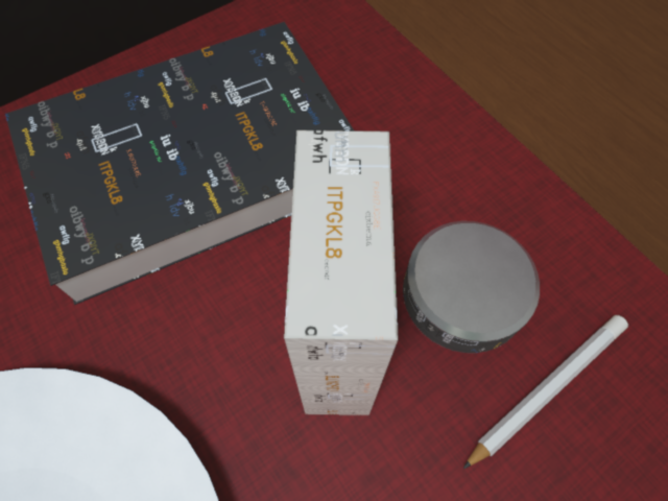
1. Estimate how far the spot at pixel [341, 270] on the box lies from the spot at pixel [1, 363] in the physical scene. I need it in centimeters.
~27.4 cm
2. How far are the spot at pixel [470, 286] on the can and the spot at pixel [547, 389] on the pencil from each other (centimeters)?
~8 cm
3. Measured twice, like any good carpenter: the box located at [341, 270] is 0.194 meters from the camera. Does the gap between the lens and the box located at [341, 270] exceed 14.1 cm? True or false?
True
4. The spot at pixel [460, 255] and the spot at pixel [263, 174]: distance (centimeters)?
~14.7 cm
